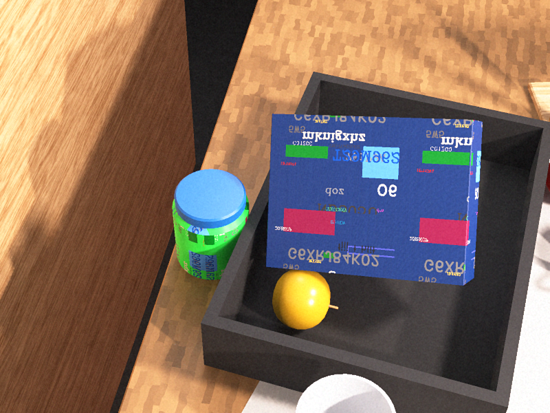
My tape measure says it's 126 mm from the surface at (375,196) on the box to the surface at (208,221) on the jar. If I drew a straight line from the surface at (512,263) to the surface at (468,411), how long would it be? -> Straight line: 172 mm.
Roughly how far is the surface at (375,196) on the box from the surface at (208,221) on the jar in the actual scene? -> From what you told me, 126 mm.
